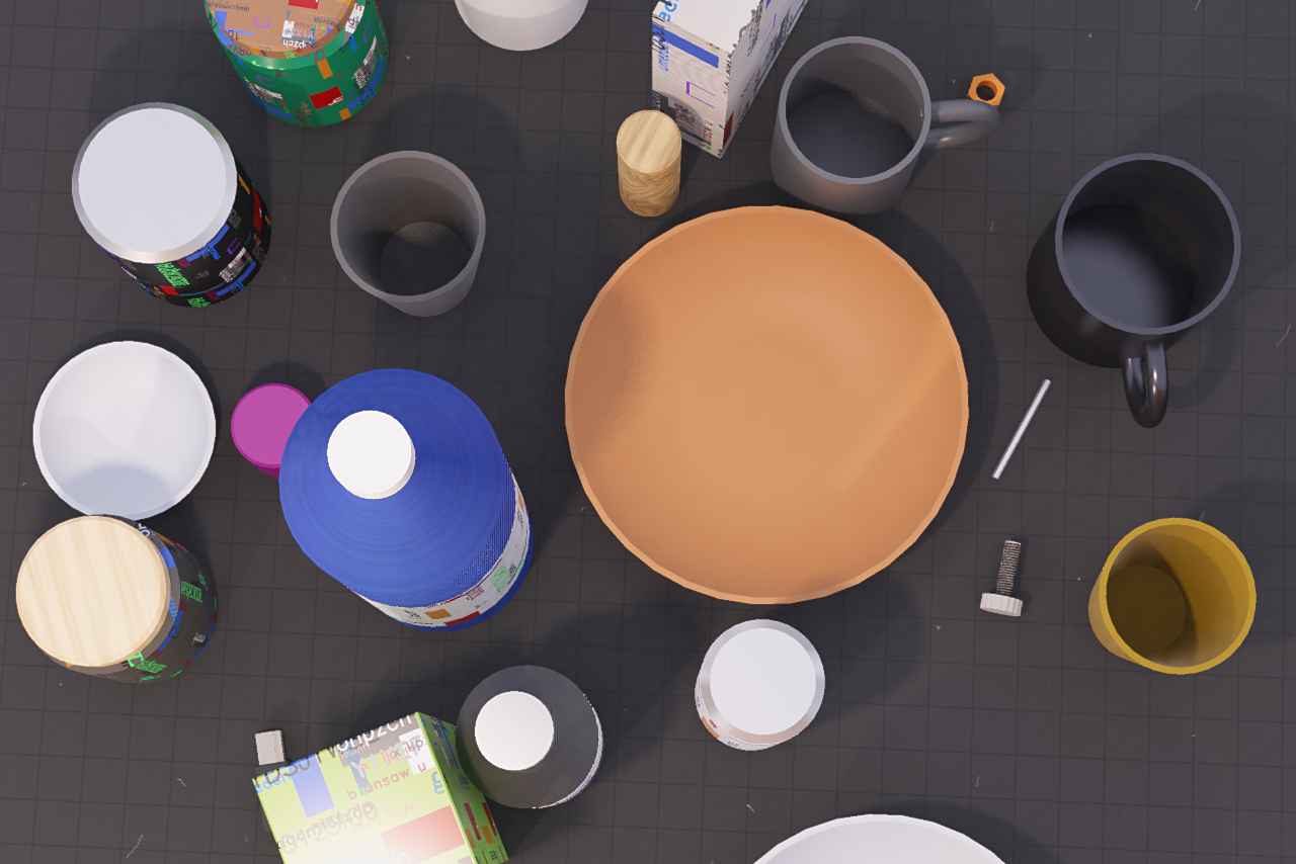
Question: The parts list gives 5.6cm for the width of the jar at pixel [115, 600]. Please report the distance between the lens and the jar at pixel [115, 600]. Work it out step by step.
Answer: Real size ≈ 5.6 cm (from the question)
Edge pixels: (93, 675), (139, 524)
Apparent size = sqrt((139 - 93)^2 + (675 - 524)^2) = 158 px
Focal length ≈ 2500 px
Distance from the camera = focal length * real size / apparent size = 2500 * 5.6 / 158 = 88.6 cm
